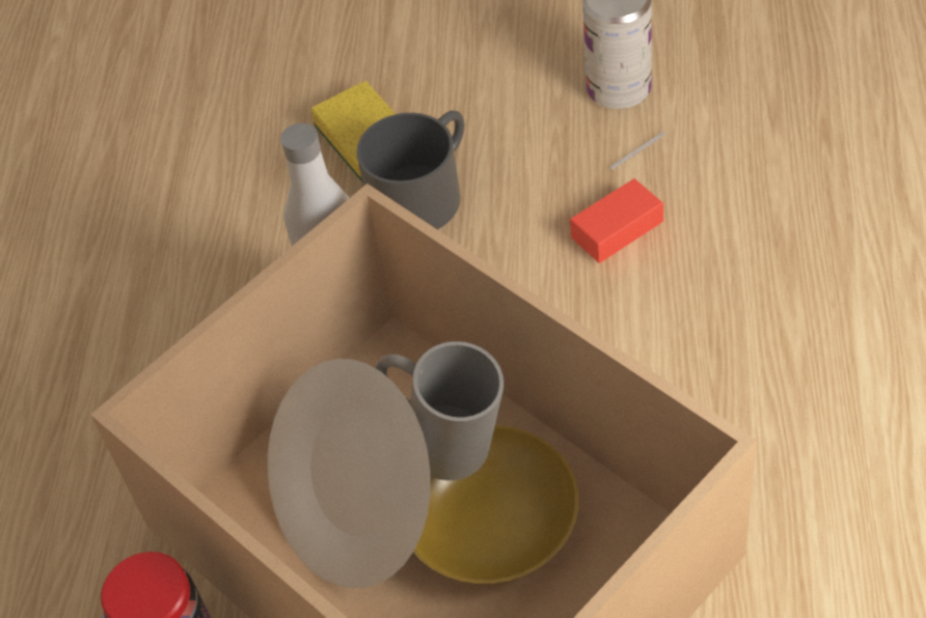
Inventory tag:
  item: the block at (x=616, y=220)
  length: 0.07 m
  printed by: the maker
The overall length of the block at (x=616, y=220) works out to 0.07 m.
